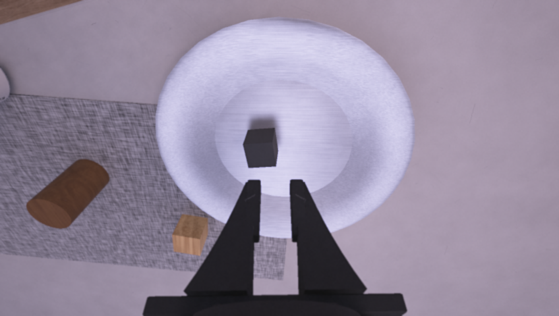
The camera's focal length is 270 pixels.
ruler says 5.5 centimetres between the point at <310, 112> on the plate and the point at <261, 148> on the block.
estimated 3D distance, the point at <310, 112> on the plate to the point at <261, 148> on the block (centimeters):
5.5
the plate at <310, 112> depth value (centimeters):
24.4
